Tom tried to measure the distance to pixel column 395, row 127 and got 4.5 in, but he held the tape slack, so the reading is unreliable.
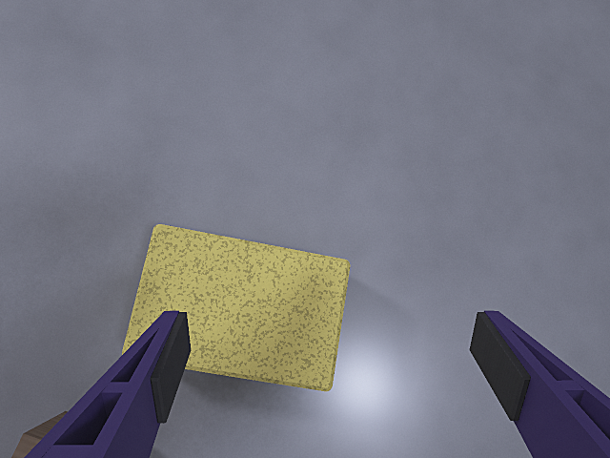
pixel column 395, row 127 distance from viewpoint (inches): 10.3
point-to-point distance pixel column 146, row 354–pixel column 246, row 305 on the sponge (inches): 4.3
